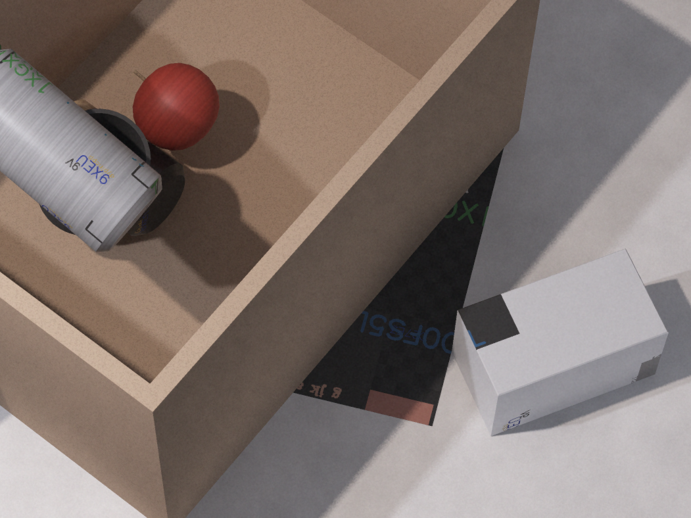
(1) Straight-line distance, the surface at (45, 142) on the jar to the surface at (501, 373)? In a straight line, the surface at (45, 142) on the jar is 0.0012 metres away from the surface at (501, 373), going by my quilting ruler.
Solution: 0.0012 metres can't be right. It looks like about 0.34 metres.
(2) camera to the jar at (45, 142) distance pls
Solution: about 1.57 metres
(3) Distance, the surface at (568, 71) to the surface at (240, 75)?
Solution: about 0.24 metres
